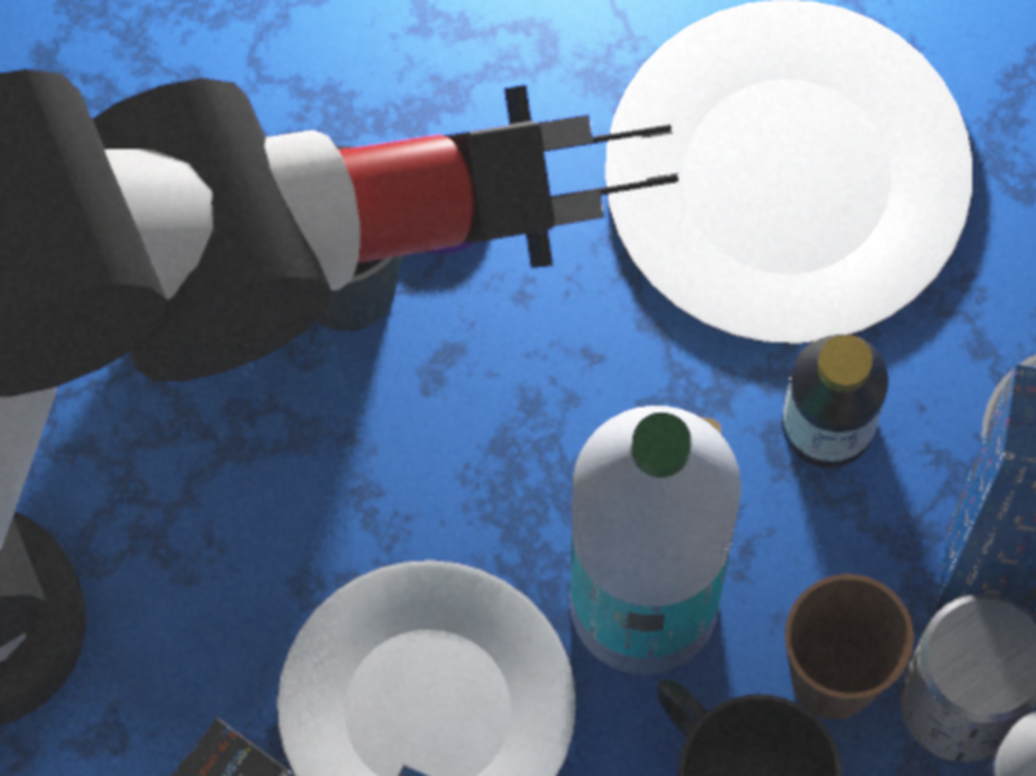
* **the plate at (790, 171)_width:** 0.22 m
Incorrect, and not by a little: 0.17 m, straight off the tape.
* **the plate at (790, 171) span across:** 0.17 m
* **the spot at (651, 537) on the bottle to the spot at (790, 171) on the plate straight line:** 0.31 m
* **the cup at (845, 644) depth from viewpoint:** 1.44 m
